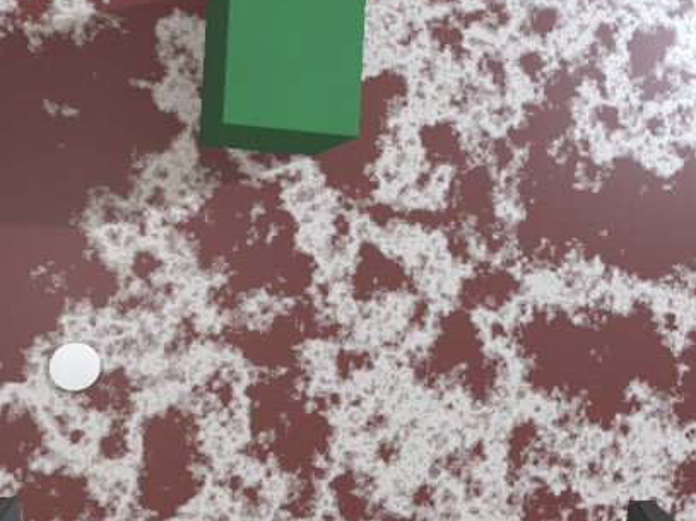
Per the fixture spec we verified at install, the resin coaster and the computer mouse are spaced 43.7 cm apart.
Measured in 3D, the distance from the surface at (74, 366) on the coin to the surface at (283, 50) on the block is 17.8 cm.
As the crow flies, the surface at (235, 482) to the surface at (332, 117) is 19.1 cm.
